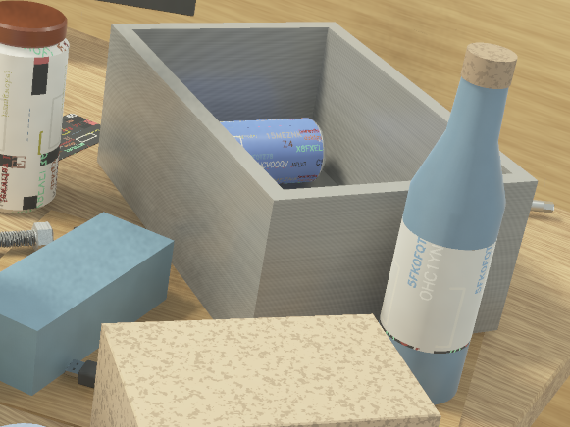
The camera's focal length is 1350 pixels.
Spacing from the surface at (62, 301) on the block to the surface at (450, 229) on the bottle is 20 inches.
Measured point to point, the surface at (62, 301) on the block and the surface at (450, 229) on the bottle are 20 inches apart.
